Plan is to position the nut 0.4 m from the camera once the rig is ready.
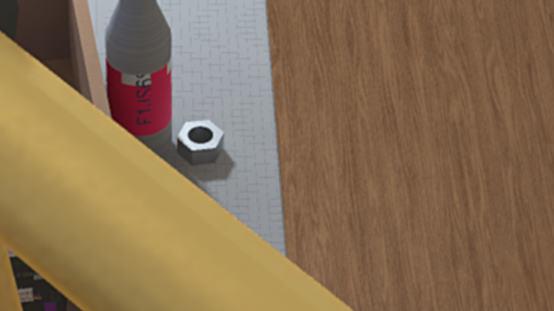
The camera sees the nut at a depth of 1.9 m.
